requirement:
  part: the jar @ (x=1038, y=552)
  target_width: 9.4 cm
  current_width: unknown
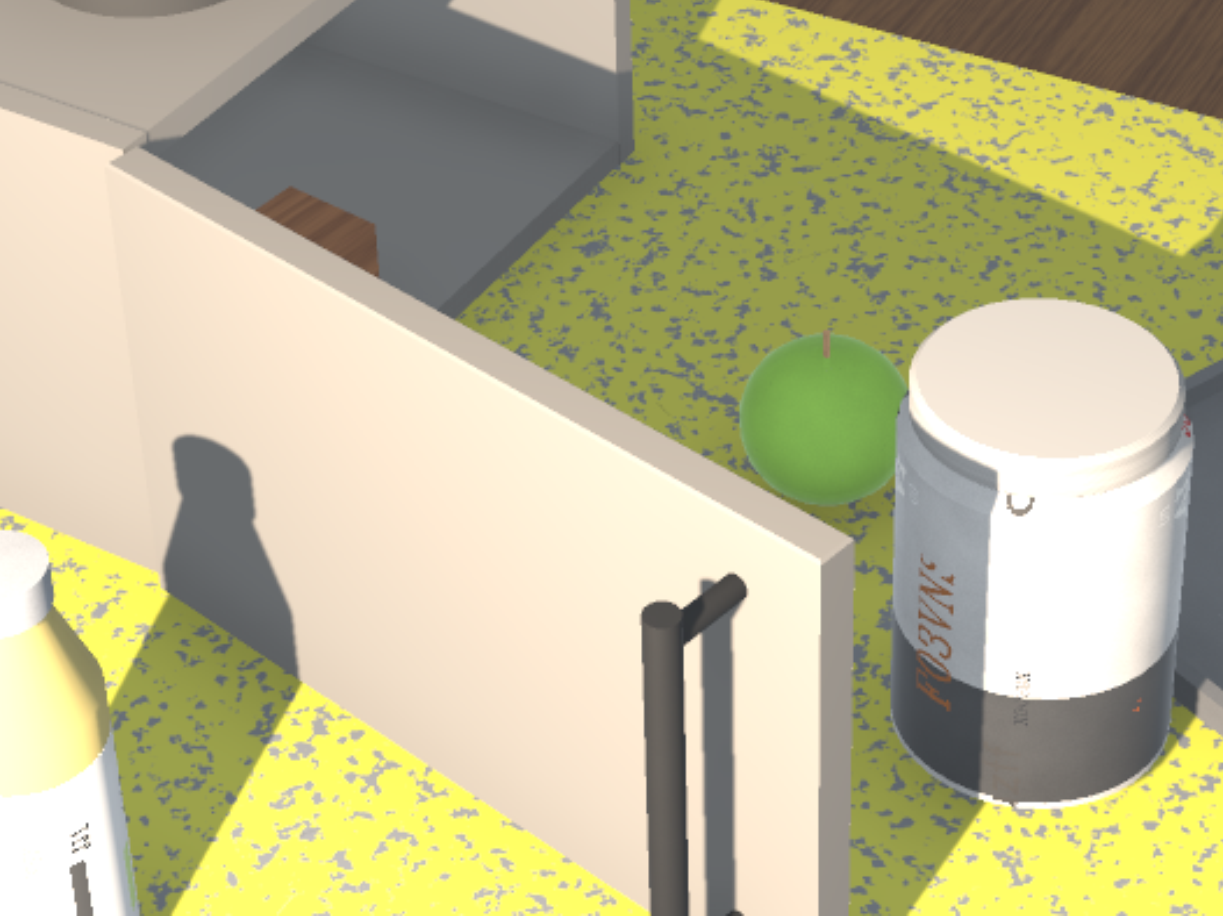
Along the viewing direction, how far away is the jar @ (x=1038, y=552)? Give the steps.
Real size ~ 8.6 cm
Opposite edges: (894, 541), (1181, 565)
Size in the image = sqrt((1181 - 894)**2 + (565 - 541)**2) = 288 px
Focal length ~ 3310 px
Distance = focal length * real size / size in the image = 3310 * 8.6 / 288 = 98.8 cm
